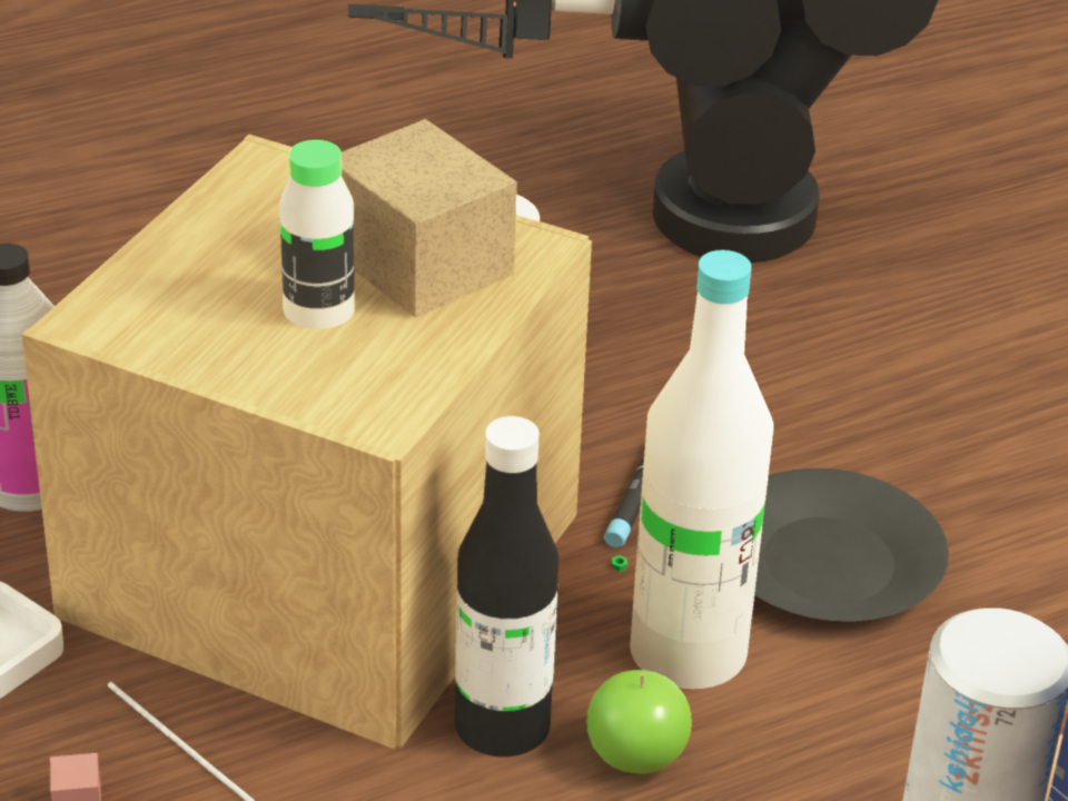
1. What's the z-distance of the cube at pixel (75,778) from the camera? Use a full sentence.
In camera coordinates, the cube at pixel (75,778) has a depth of 1.47m.
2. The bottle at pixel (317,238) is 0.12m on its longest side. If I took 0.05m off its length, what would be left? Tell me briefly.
It works out to 0.07m.
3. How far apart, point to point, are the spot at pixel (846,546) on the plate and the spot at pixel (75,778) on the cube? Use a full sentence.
Measured point to point, the spot at pixel (846,546) on the plate and the spot at pixel (75,778) on the cube are 0.57m apart.
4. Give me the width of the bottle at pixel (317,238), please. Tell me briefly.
The bottle at pixel (317,238) has a width of 0.04m.
